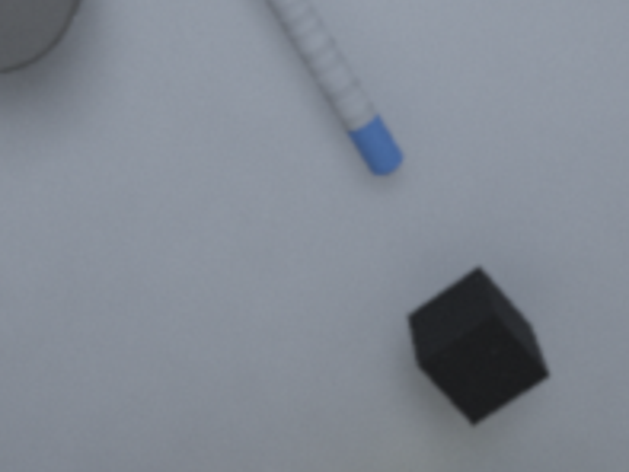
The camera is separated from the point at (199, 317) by 30.6 centimeters.
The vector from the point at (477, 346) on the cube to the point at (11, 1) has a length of 12.9 centimeters.
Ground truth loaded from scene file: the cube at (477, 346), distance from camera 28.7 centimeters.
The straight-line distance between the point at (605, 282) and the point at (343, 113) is 8.1 centimeters.
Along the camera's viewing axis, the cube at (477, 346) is 28.7 centimeters out.
